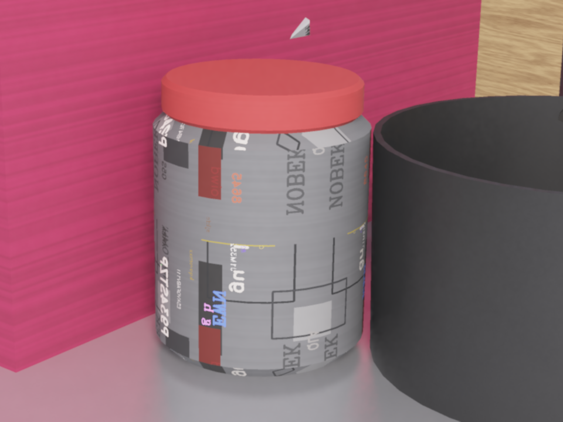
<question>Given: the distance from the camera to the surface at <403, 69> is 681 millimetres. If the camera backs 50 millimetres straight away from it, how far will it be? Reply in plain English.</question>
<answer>It works out to 731 millimetres.</answer>
